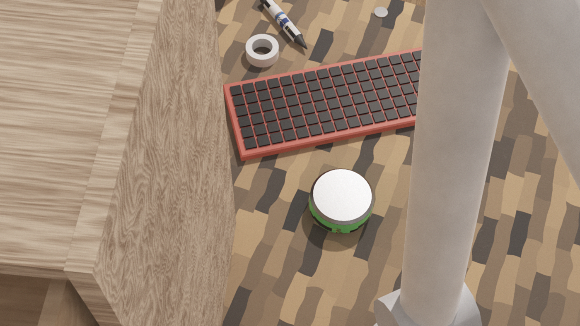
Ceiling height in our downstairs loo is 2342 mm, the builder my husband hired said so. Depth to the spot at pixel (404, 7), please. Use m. 1.16 metres
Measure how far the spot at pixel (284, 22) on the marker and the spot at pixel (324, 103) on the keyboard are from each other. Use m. 0.166 metres
